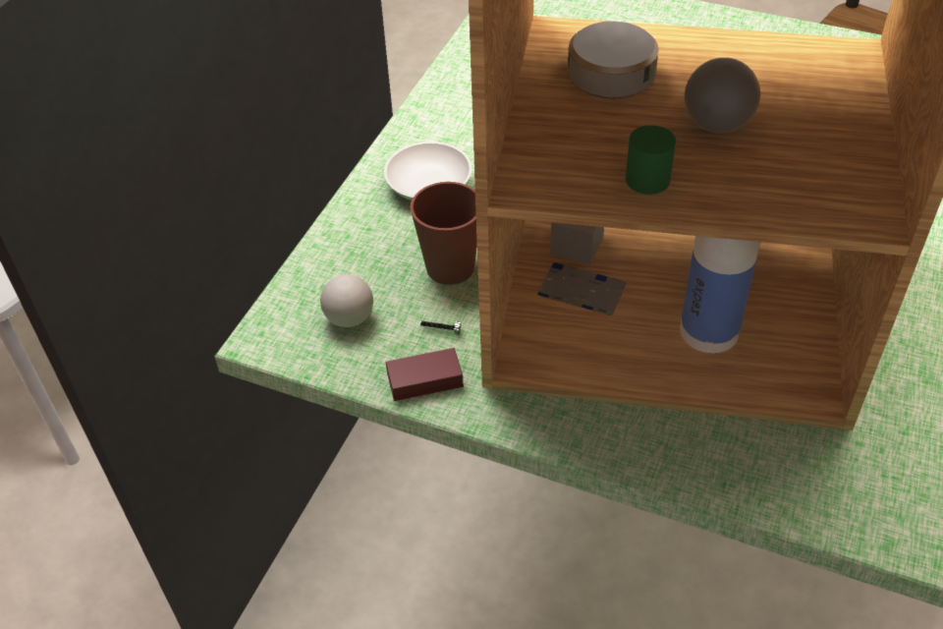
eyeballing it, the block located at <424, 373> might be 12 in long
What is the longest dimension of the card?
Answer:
about 3.3 in
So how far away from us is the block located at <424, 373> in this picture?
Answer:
about 43.4 in
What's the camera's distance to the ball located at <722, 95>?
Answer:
about 37 in
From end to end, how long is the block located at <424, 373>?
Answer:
about 2.9 in
